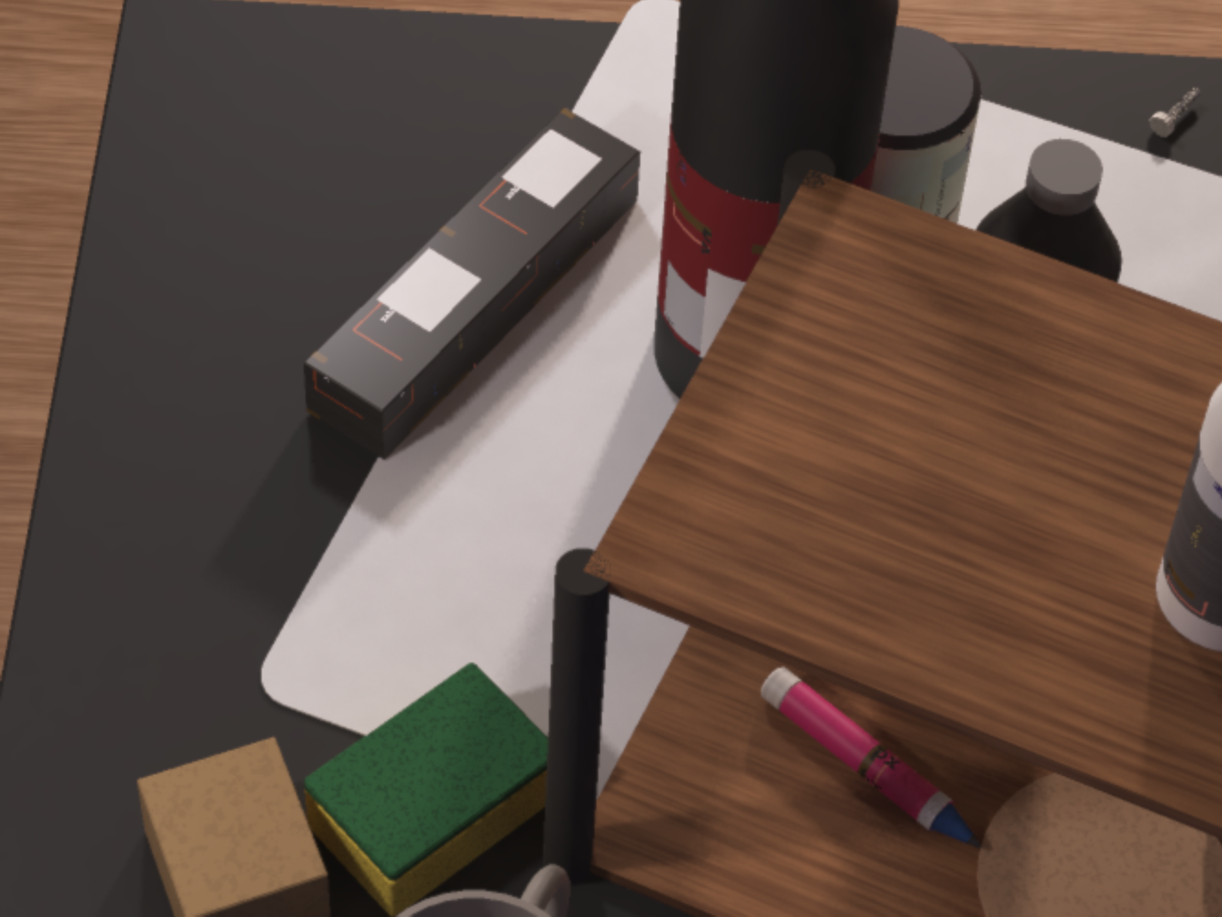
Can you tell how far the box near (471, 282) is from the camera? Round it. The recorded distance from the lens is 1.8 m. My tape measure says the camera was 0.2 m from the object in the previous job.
1.8 m
